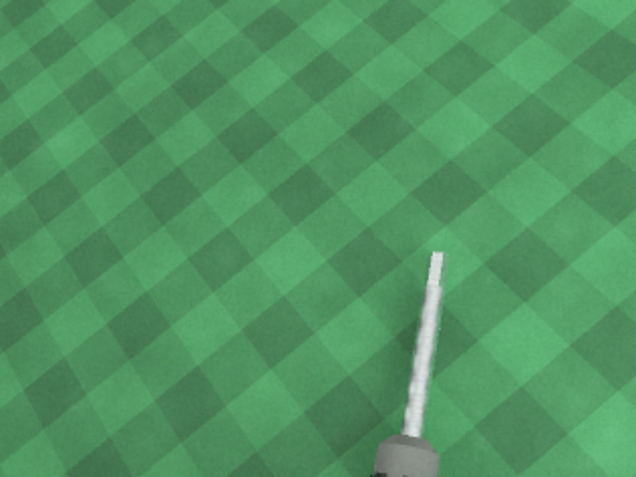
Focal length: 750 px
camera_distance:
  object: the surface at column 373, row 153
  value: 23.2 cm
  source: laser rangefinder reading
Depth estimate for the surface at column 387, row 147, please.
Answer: About 23.2 cm.
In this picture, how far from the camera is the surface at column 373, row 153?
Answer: 23.2 cm.
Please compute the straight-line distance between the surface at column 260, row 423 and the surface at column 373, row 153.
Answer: About 8.8 cm.
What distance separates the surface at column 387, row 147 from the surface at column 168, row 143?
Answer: About 7.7 cm.
